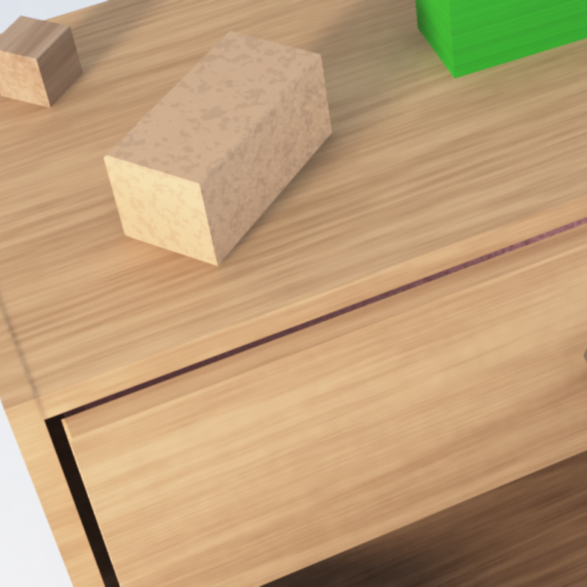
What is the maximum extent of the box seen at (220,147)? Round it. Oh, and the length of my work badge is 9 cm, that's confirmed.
9 cm
